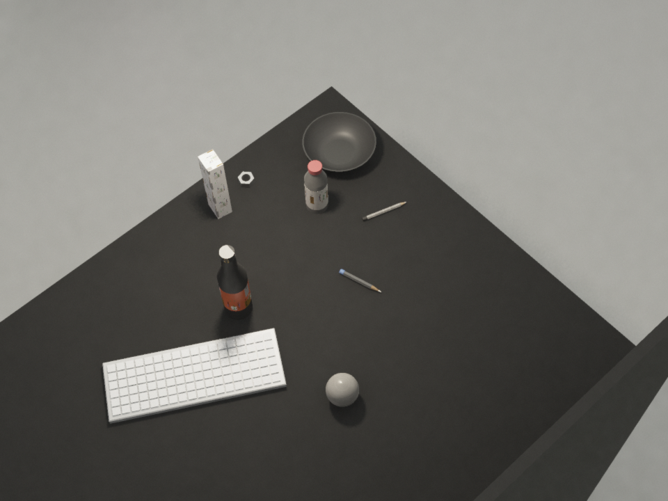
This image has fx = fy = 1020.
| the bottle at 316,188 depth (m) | 2.19 |
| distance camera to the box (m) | 2.17 |
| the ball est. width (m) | 0.06 |
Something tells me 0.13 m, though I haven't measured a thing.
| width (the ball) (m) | 0.06 |
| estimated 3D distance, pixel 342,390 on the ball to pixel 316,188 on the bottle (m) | 0.46 |
